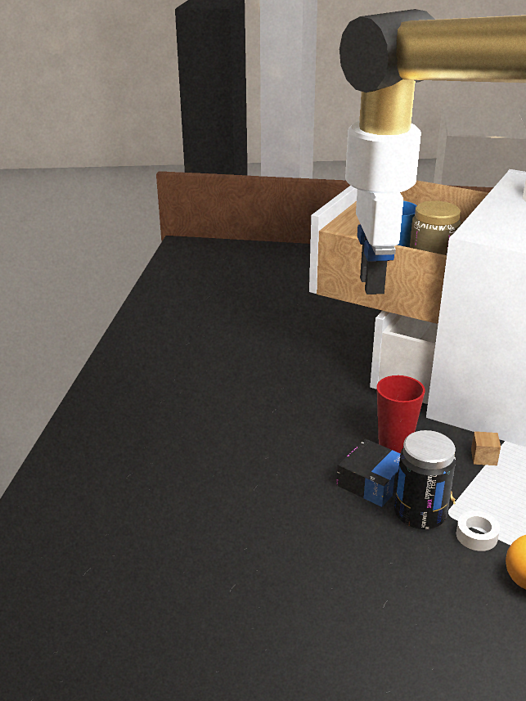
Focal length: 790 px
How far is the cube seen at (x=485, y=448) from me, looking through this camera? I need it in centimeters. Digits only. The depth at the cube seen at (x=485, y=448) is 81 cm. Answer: 81
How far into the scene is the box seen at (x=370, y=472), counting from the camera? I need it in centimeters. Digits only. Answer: 77.1
